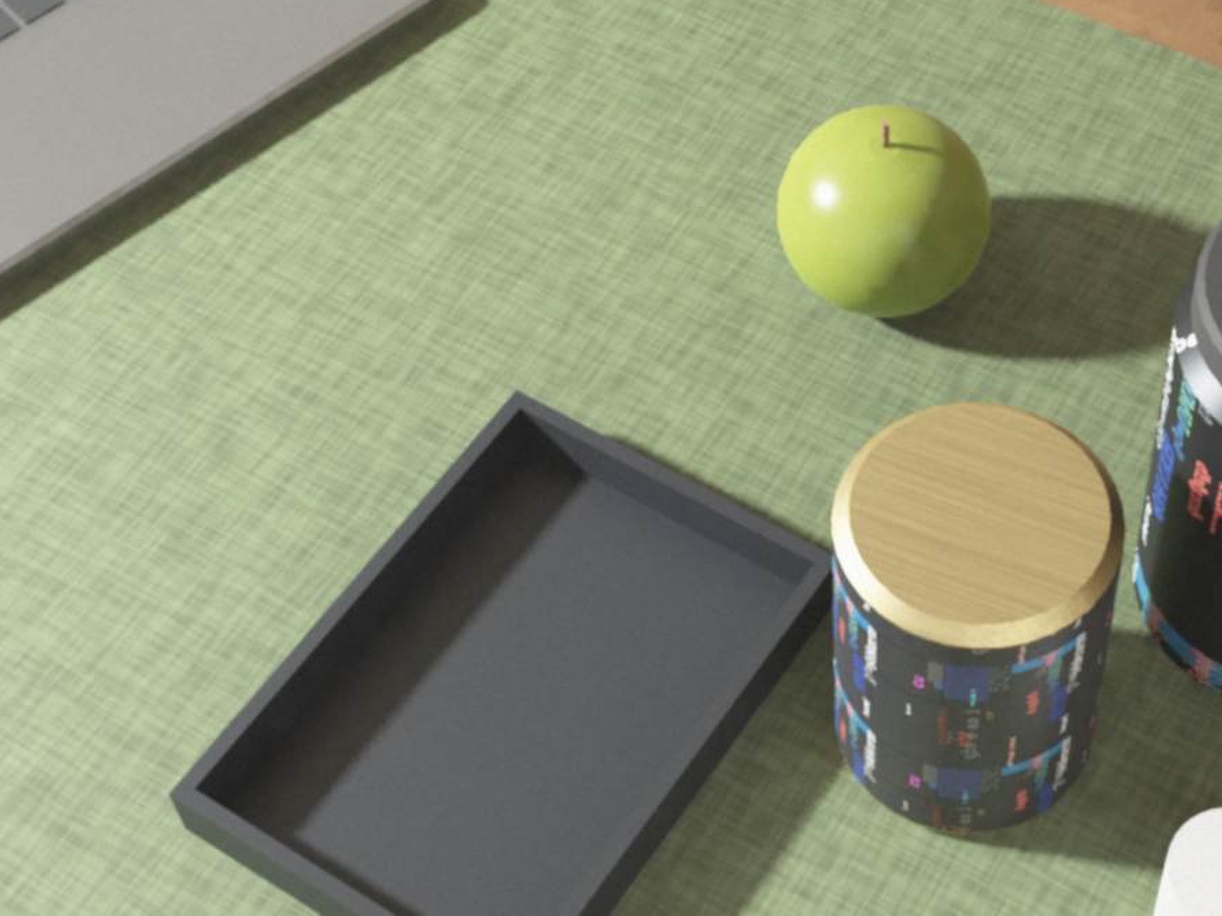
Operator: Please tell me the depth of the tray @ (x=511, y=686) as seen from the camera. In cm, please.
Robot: 71.3 centimeters.
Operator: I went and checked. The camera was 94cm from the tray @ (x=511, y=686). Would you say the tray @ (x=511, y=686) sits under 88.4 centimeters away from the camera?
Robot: No.
